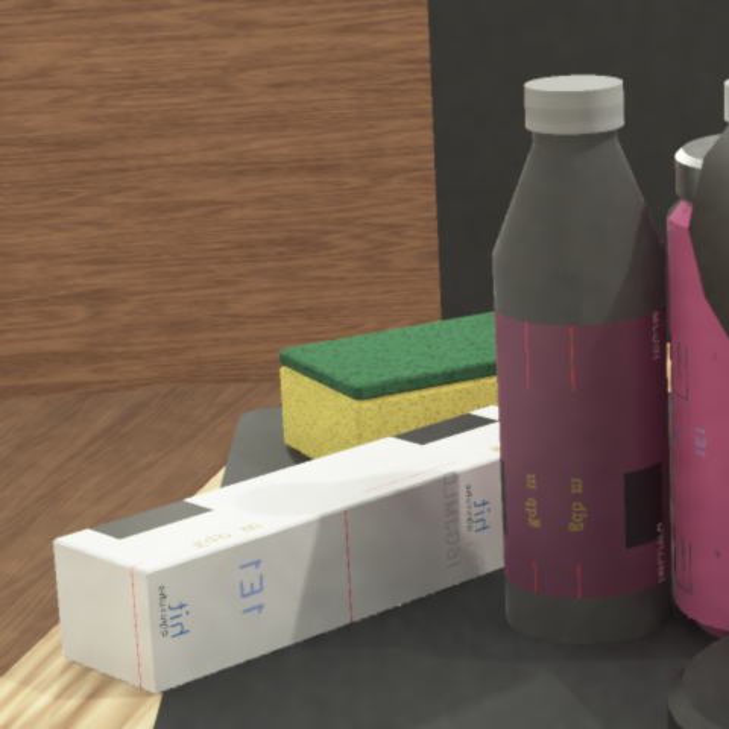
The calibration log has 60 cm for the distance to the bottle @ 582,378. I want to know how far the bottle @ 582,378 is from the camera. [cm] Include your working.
Depth = 60.0 cm (given)
Answer: 60.0 cm
